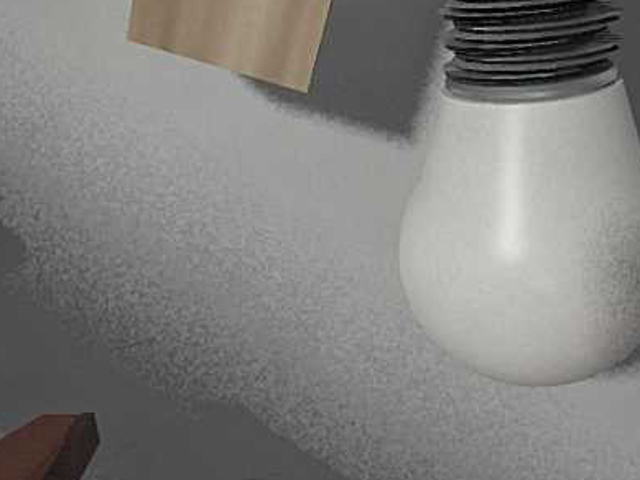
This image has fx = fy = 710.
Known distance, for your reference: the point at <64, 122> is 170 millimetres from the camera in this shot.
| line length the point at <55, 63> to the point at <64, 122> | 14 millimetres. |
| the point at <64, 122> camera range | 170 millimetres. |
